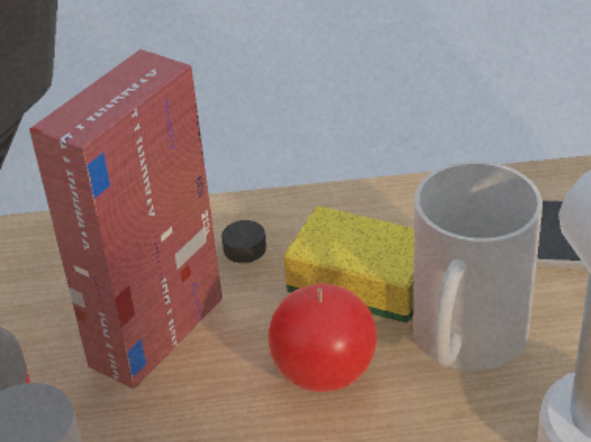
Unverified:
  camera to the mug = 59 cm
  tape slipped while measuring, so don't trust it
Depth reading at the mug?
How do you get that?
Real size ≈ 13.7 cm
Edges: (475, 371), (479, 161)
Size in the image = √((479 - 475)² + (371 - 161)²) = 210 px
Focal length ≈ 1120 px
Depth = focal length · real size / size in the image = 1120 · 13.7 / 210 = 73.1 cm
